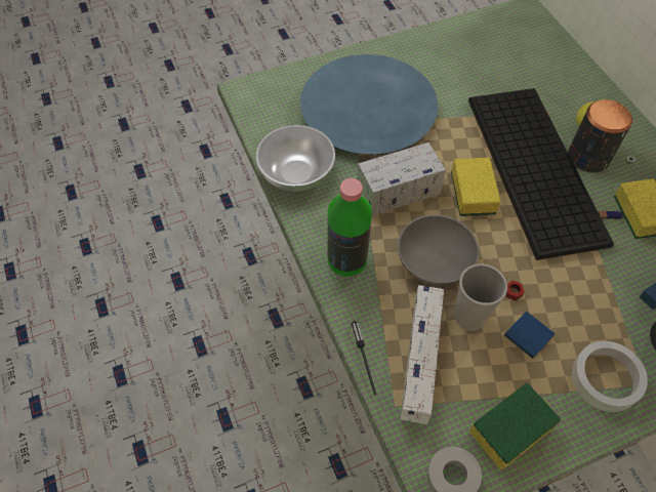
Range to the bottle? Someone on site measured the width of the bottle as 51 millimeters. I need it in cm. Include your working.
Real span = 5.1 cm (from the question)
Opposite edges: (328, 226), (370, 228)
Span in pixels = √((370 − 328)² + (228 − 226)²) = 42 px
Focal length ≈ 670 px
Distance from the camera = focal length × real span / span in pixels = 670 × 5.1 / 42 = 81.4 cm
